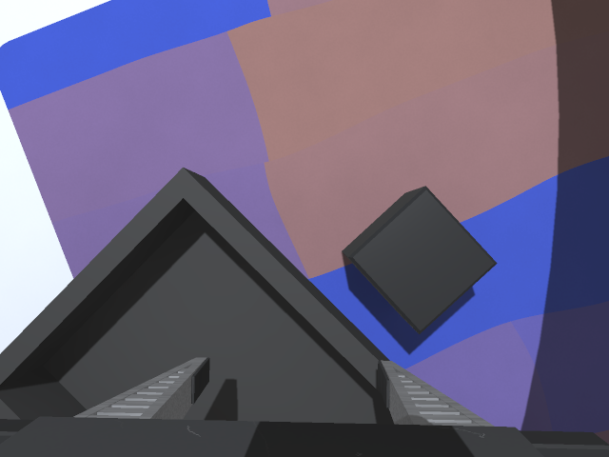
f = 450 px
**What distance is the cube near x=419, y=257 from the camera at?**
0.156 m.

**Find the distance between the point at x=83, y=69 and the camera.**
0.195 m.

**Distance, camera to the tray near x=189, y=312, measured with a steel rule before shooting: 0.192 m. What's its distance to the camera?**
0.192 m.

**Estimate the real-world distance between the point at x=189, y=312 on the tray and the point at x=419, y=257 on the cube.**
0.099 m.

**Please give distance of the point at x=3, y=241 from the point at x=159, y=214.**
0.088 m.

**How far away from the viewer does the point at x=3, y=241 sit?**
0.197 m.

